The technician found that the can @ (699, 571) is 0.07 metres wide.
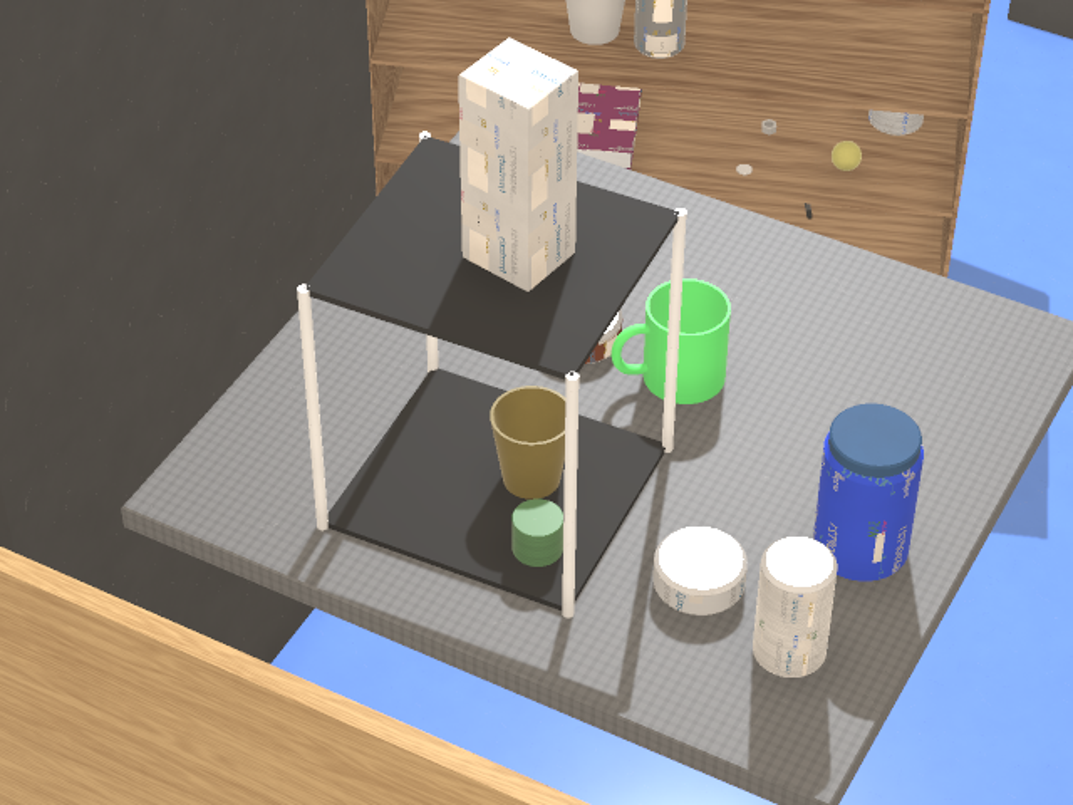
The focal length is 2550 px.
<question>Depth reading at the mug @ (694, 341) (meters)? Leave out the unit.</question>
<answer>2.1</answer>
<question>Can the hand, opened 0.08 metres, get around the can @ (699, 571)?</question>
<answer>Yes.</answer>
